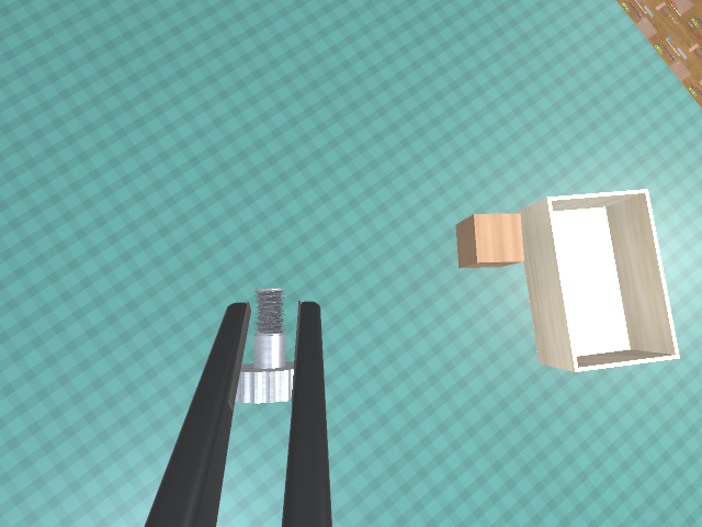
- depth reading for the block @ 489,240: 26.2 cm
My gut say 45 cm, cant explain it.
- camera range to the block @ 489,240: 26.2 cm
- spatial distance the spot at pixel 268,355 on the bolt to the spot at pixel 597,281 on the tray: 24.1 cm
